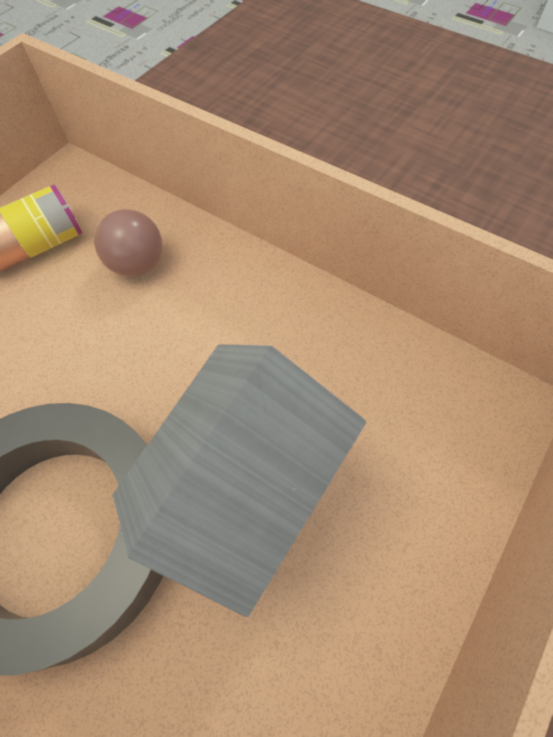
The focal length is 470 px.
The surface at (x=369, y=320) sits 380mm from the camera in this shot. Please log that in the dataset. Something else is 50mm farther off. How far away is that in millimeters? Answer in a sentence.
Going by the figure you gave, it's 430mm.

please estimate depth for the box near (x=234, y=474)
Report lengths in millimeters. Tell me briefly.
211mm from the camera.

